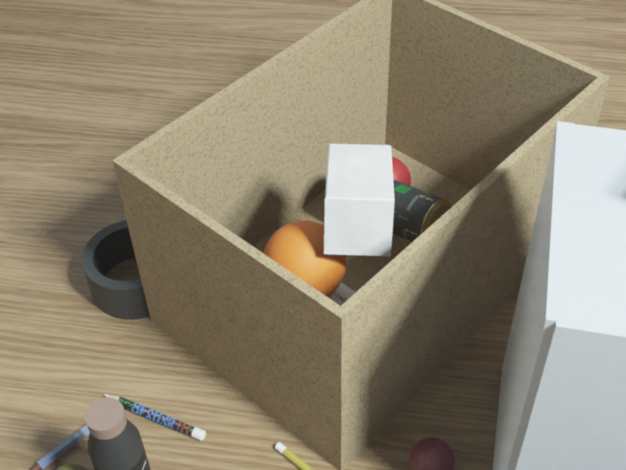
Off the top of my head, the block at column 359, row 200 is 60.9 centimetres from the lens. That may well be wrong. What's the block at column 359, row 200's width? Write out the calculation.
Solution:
Depth ≈ 74.0 cm
Edge pixels: (325, 198), (394, 201)
Size in the image = √((394 − 325)² + (201 − 198)²) = 69 px
Focal length ≈ 900 px
Actual size = depth × size in the image ÷ focal length = 74.0 × 69 ÷ 900 = 5.7 cm
